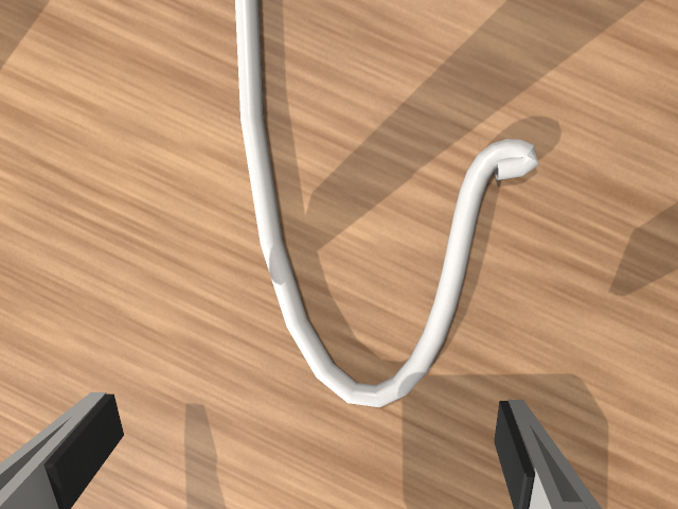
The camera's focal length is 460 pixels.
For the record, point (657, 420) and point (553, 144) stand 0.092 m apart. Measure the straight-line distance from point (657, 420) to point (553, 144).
0.092 m
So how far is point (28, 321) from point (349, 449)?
0.119 m
